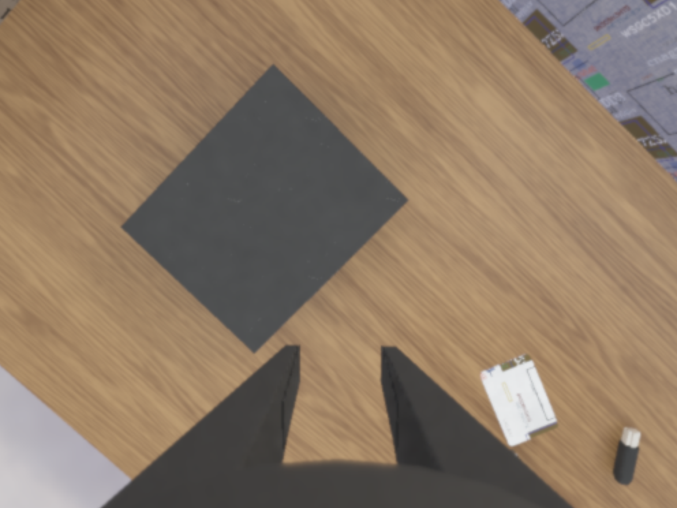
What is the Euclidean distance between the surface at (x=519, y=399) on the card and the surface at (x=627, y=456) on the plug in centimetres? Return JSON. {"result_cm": 11.7}
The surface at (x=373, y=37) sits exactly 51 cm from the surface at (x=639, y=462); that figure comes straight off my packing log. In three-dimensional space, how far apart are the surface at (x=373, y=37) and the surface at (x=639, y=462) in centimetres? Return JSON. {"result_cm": 51}
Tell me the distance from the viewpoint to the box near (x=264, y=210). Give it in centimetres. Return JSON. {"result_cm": 29.9}
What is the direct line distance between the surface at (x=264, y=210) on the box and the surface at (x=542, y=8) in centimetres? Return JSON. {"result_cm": 66.8}
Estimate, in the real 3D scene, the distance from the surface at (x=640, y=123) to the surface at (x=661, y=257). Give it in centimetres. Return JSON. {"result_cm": 46.7}
